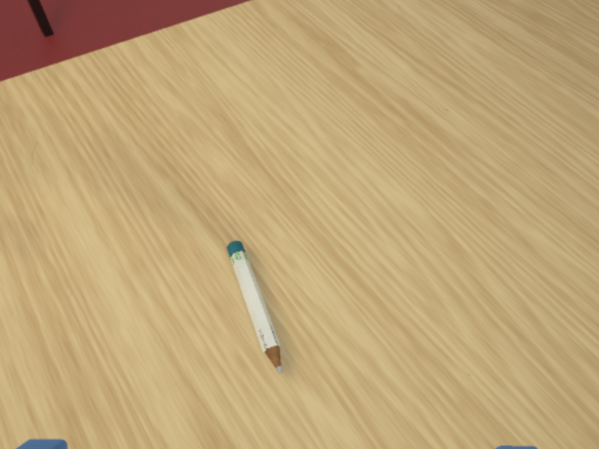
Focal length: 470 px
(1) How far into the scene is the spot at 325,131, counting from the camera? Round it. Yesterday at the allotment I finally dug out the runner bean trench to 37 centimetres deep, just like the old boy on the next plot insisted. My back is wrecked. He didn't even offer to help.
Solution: 37 centimetres or so.
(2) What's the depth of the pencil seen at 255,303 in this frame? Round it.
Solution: Looks like 27 centimetres.
